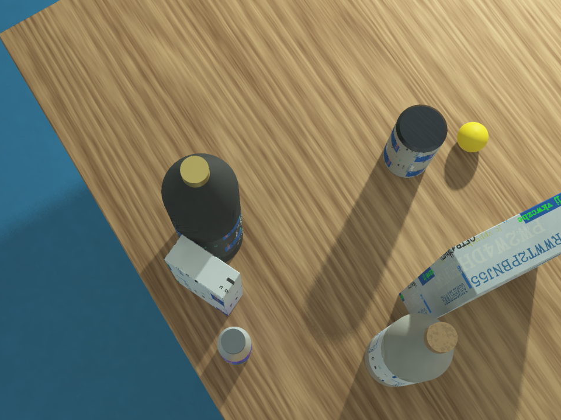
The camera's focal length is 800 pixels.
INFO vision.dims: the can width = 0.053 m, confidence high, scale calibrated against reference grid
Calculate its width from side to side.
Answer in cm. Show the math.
Actual size ~ 5.3 cm (your figure)
No estimate is needed, so the answer is 5.3 cm.
